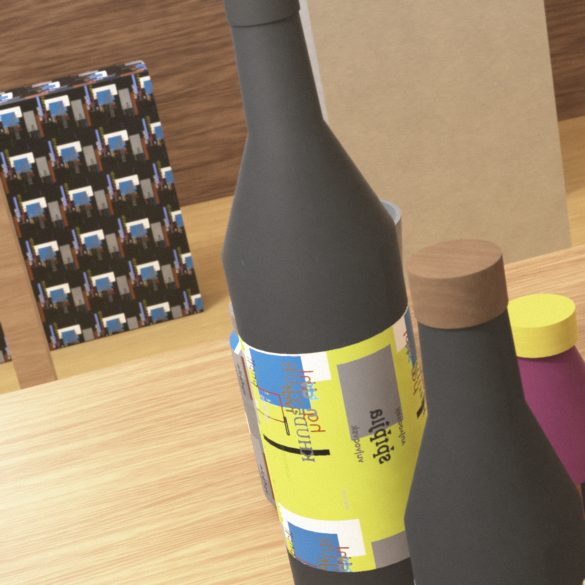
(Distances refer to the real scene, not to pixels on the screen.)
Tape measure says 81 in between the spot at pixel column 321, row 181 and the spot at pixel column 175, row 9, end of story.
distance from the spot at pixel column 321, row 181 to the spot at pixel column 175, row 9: 81 in
